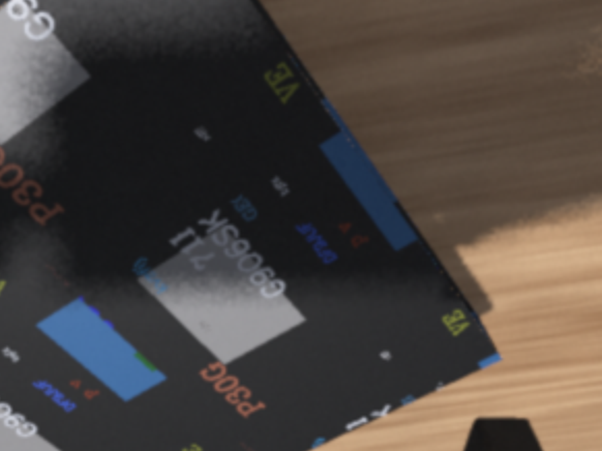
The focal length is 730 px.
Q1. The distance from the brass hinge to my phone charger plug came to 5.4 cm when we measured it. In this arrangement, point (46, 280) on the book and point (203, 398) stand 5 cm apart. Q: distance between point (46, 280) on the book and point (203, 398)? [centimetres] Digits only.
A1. 5

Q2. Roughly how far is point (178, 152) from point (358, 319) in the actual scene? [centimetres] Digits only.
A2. 5.8

